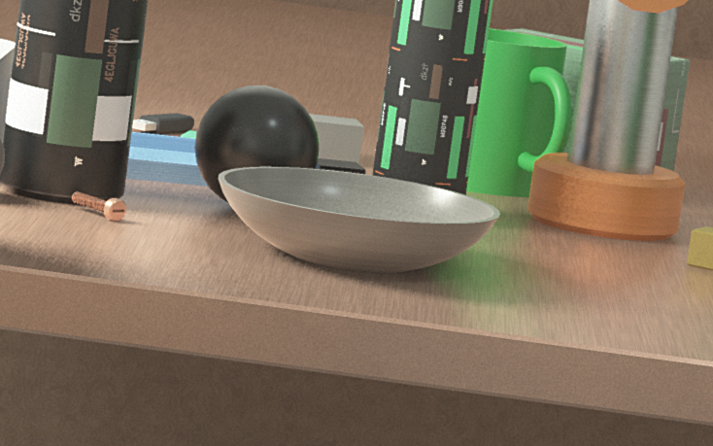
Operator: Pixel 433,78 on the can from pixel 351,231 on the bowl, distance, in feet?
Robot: 0.7
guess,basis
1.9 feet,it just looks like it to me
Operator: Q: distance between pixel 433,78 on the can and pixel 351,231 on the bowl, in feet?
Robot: 0.7
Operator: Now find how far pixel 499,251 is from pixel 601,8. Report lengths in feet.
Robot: 0.6
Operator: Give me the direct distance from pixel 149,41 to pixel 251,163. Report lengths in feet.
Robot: 2.5
